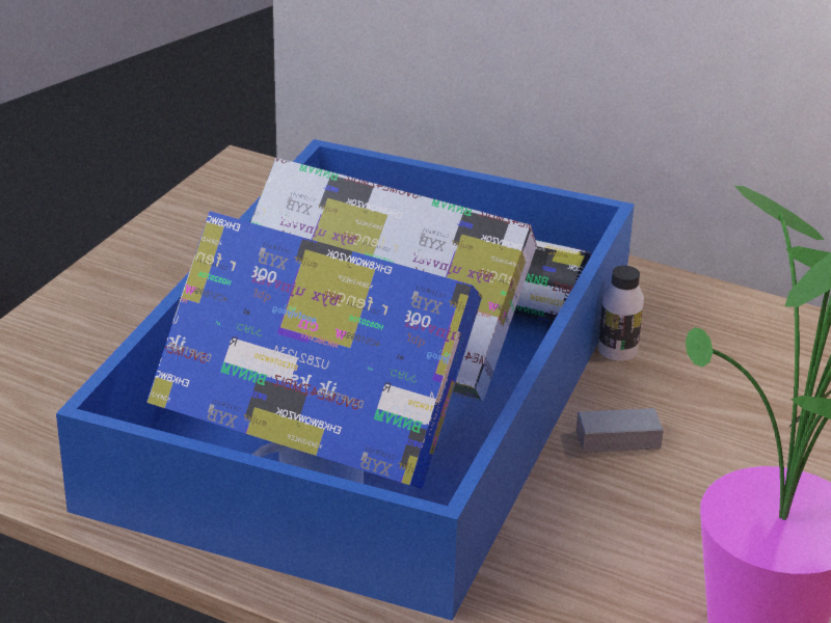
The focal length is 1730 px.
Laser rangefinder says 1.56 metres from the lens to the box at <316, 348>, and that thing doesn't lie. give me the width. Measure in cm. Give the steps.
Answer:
Depth: about 156.0 cm (your figure)
Opposite edges: (284, 444), (346, 249)
Span in pixels = sqrt((346 - 284)^2 + (444 - 249)^2) = 205 px
Actual span = depth * span in pixels / focal length = 156.0 * 205 / 1730 = 18.5 cm
